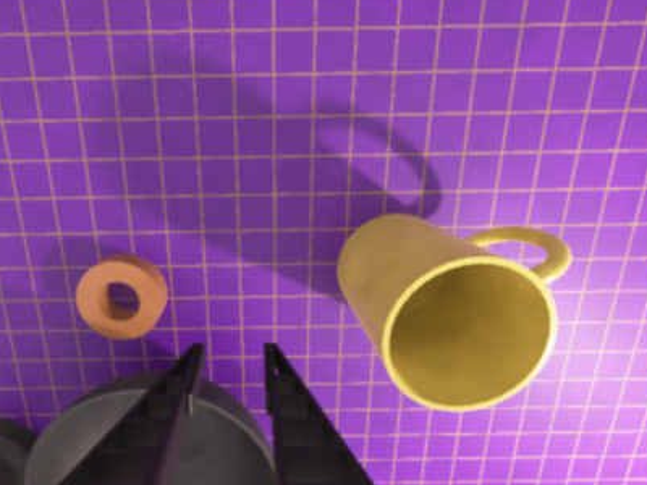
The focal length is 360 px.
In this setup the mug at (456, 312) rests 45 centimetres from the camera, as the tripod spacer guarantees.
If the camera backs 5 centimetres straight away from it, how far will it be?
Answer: 50 centimetres
